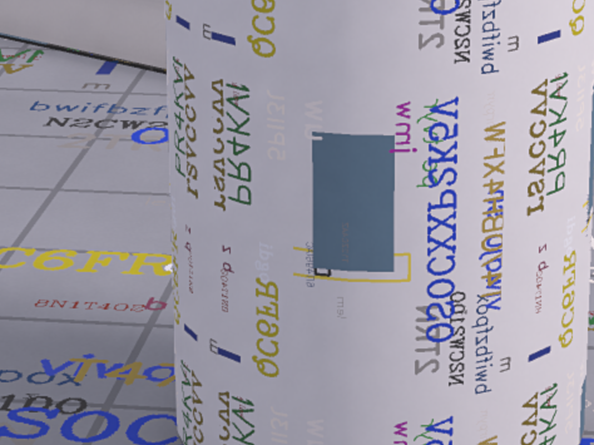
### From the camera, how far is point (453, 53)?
35.9 centimeters

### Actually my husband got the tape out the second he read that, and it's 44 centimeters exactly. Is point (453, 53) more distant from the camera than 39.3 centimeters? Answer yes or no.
yes

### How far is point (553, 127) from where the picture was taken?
45.9 centimeters

